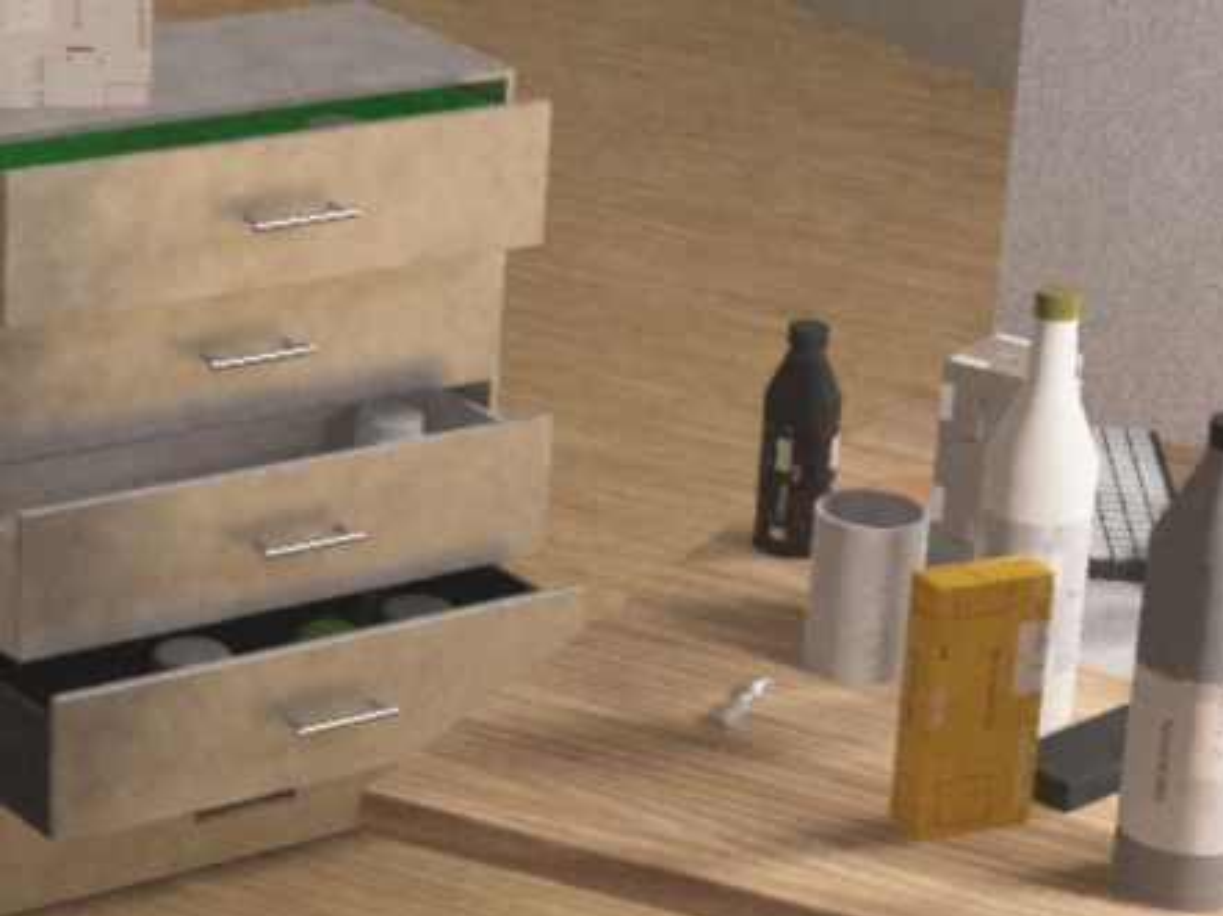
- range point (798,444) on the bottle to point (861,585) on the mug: 0.23 metres
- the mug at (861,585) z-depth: 3.13 metres
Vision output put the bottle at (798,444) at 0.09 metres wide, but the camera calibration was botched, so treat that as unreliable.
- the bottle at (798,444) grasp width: 0.06 metres
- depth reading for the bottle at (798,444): 3.33 metres
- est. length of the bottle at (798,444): 0.18 metres
